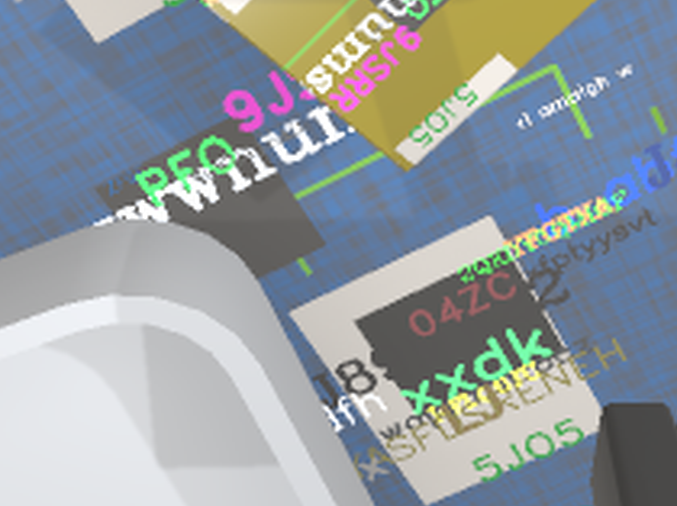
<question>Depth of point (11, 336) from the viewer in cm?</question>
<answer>About 23.6cm.</answer>
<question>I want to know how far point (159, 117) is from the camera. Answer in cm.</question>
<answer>About 24.2cm.</answer>
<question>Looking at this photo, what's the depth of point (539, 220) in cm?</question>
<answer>About 26.5cm.</answer>
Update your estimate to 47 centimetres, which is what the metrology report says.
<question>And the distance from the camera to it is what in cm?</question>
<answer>47cm.</answer>
